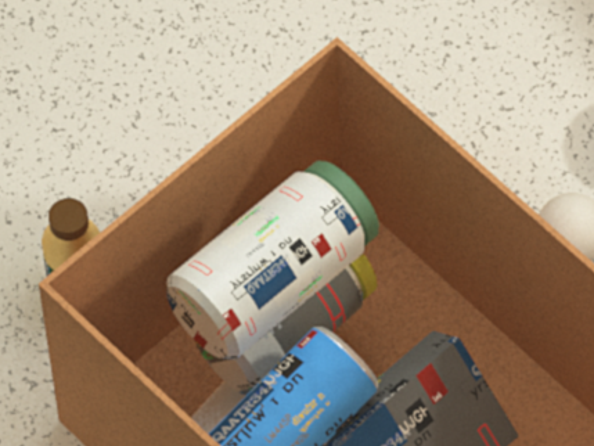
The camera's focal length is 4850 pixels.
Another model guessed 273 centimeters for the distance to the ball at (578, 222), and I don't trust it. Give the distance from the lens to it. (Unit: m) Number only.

3.73

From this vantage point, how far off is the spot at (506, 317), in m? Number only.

3.71

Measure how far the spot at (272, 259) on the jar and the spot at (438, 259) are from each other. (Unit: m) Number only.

0.25

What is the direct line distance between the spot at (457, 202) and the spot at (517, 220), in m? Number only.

0.08

